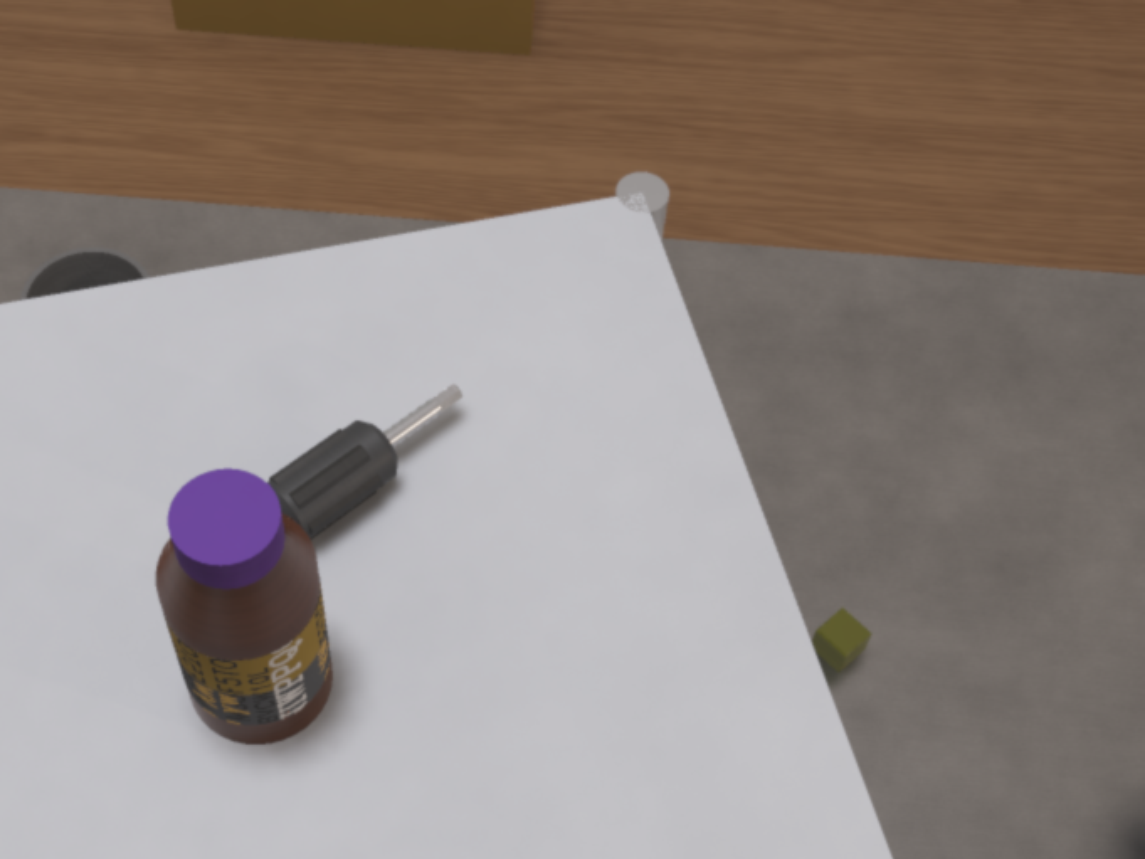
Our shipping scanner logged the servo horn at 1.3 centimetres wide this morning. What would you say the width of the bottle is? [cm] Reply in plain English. The true width of the bottle is 4.4 centimetres.
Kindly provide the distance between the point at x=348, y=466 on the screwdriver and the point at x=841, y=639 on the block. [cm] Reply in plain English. From the point at x=348, y=466 on the screwdriver to the point at x=841, y=639 on the block it is 37.1 centimetres.
